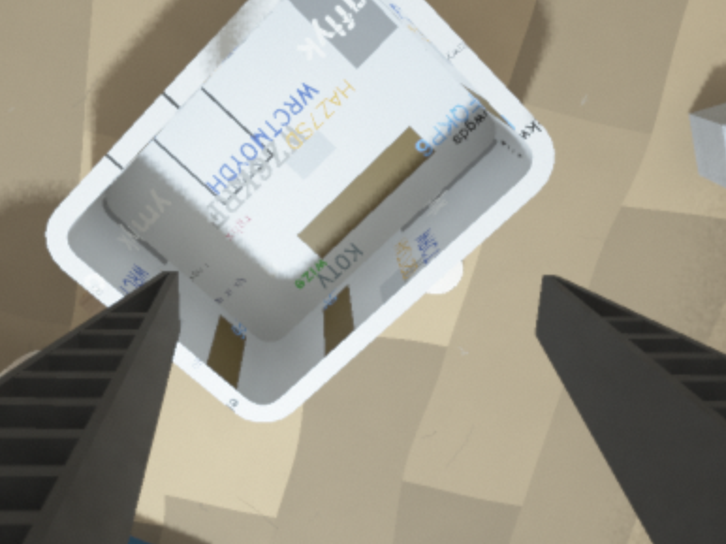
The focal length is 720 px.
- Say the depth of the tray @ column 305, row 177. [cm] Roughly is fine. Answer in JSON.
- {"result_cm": 26}
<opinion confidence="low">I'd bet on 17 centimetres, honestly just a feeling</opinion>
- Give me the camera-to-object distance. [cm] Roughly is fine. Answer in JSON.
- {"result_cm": 26}
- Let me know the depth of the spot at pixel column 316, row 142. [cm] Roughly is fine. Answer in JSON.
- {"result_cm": 25}
